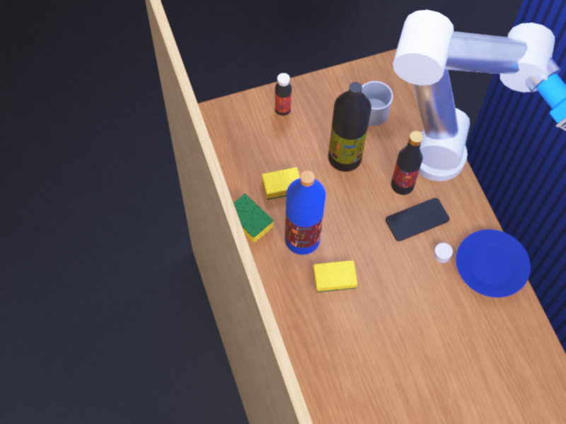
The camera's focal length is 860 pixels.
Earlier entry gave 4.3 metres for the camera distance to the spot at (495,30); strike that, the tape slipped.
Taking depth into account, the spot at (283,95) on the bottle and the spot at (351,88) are 0.3 metres apart.
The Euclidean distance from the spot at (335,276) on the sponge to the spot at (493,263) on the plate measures 0.39 metres.
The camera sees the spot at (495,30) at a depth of 3.59 metres.
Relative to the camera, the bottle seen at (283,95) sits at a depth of 2.21 metres.
